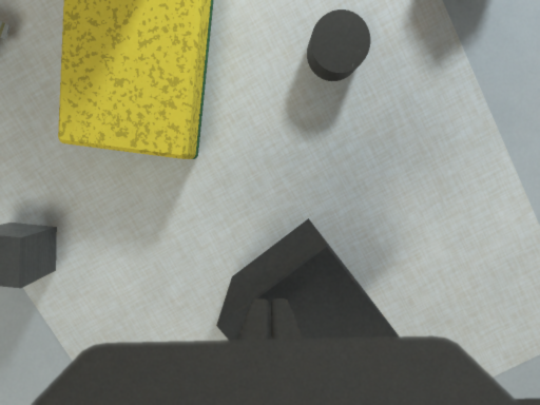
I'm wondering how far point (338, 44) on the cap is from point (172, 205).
About 12.9 cm.
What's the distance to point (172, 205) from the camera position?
About 18.6 cm.
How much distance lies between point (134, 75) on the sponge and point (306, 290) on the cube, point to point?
About 13.1 cm.
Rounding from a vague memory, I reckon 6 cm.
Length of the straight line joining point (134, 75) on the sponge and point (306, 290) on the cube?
About 13.1 cm.
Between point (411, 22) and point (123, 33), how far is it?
About 15.5 cm.
